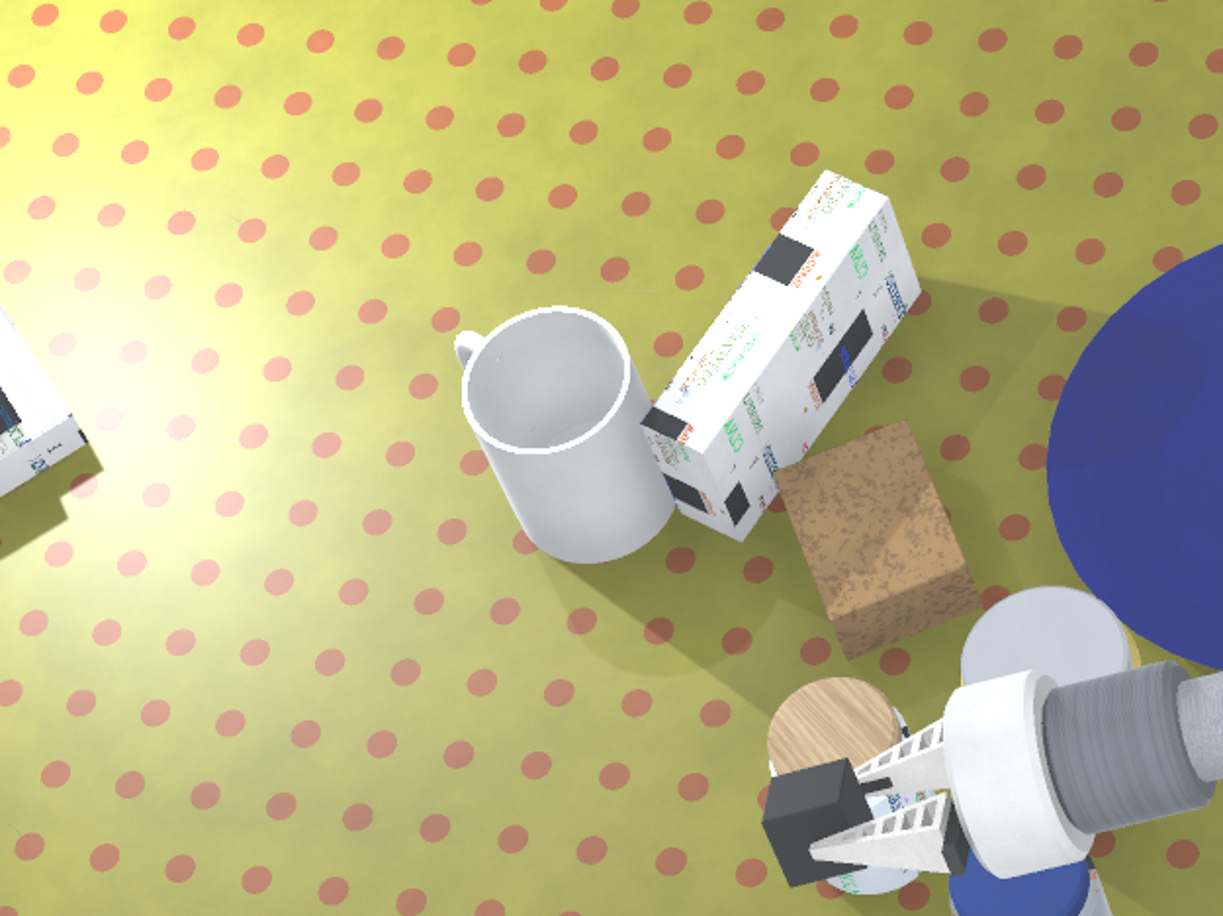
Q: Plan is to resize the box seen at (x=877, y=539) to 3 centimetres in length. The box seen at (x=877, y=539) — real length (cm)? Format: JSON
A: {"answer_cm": 10}
